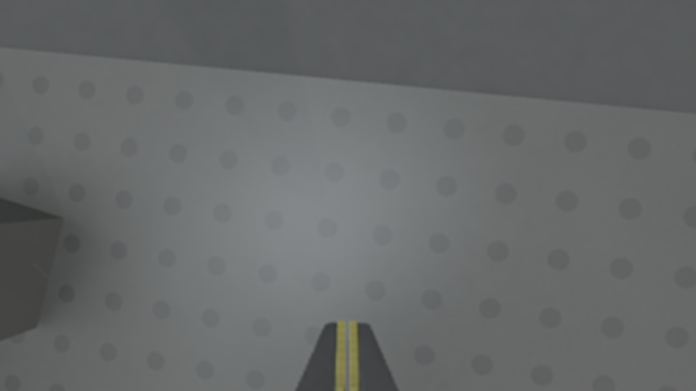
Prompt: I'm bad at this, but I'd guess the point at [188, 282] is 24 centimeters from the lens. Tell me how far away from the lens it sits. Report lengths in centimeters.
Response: The depth is 13.6 centimeters.

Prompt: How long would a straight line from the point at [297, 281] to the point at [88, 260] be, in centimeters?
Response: They're about 5.7 centimeters apart.

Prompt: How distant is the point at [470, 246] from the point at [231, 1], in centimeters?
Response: That's roughly 8.4 centimeters.

